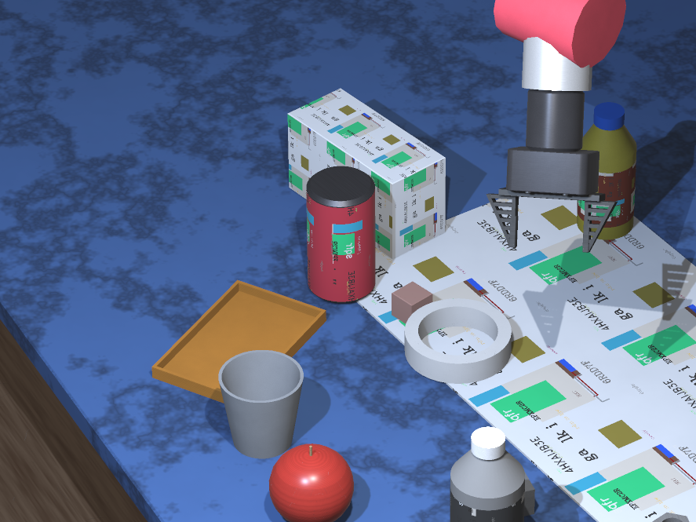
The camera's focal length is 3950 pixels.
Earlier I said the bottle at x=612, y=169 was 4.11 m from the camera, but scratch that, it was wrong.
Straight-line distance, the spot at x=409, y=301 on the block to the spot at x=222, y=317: 0.18 m.
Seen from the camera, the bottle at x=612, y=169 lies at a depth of 3.86 m.
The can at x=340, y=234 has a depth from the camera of 3.78 m.
